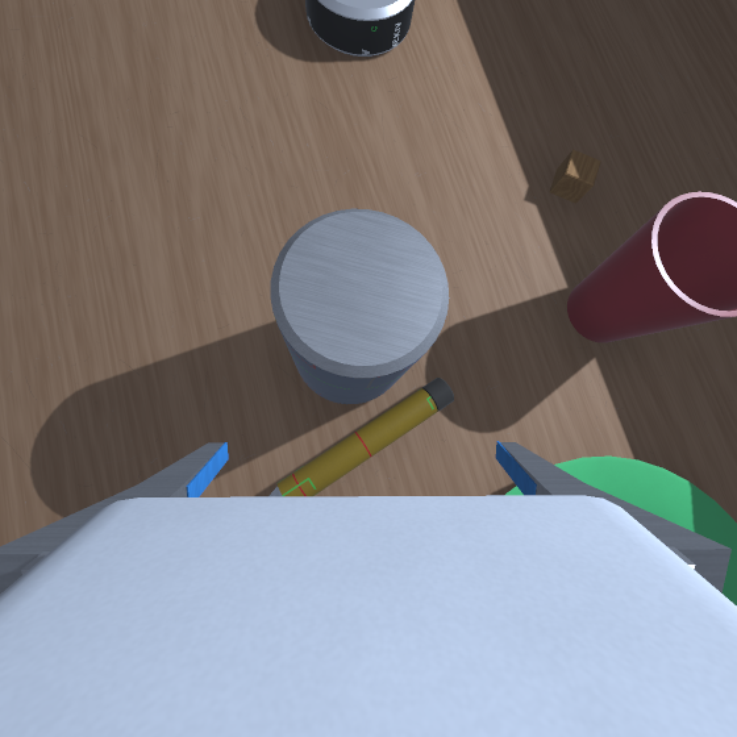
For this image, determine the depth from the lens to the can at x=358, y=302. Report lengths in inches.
About 6.2 inches.

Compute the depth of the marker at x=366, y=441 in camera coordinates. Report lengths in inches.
About 9.3 inches.

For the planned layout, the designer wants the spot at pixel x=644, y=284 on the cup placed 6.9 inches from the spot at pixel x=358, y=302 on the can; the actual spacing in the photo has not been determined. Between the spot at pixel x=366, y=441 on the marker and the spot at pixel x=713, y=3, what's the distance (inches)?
About 20.1 inches.

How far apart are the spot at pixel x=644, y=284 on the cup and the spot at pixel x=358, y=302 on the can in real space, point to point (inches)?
About 6.3 inches.

